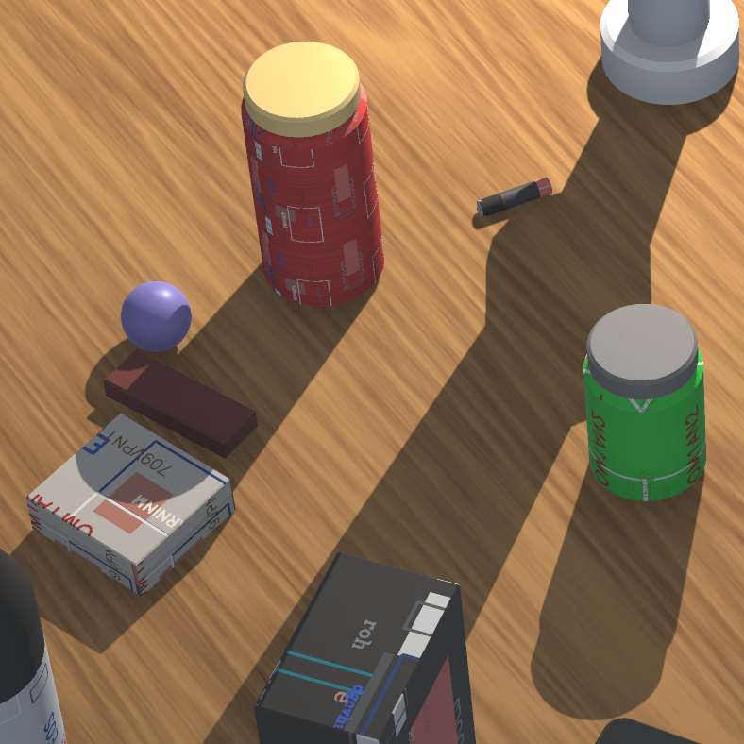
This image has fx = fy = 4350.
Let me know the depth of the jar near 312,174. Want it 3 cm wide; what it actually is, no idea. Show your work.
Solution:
Physical size ≈ 6.9 cm
Opposite edges: (251, 180), (374, 166)
Apparent size = sqrt((374 - 251)^2 + (180 - 166)^2) = 124 px
Depth = focal length * physical size / apparent size = 4350 * 6.9 / 124 = 242.1 cm
